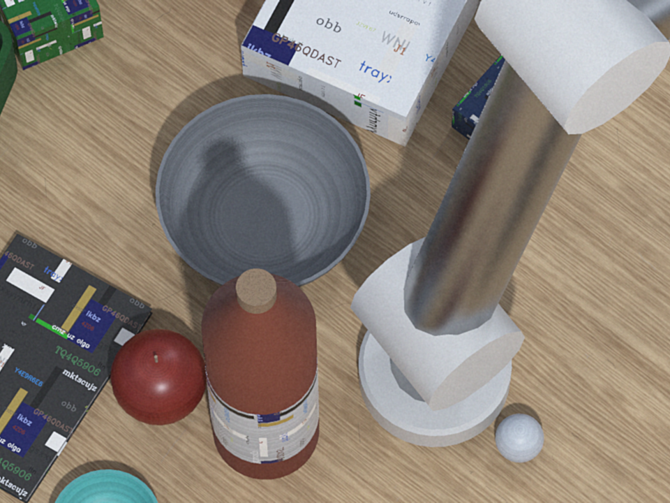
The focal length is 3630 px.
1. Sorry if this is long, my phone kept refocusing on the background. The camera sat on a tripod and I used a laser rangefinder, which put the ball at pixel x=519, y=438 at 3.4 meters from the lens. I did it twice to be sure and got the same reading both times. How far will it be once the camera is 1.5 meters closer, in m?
1.9
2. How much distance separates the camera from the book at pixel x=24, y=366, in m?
3.47
